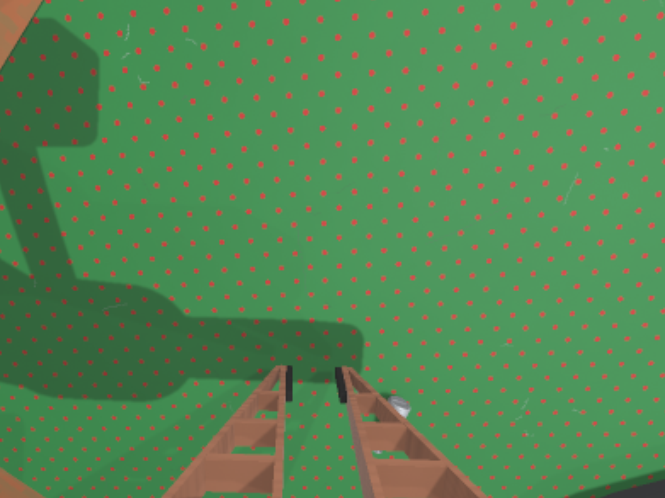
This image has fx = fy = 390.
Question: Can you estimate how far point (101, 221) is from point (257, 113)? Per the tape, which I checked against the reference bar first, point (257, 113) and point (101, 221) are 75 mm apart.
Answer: 75 mm

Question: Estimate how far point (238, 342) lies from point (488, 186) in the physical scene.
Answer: 116 mm

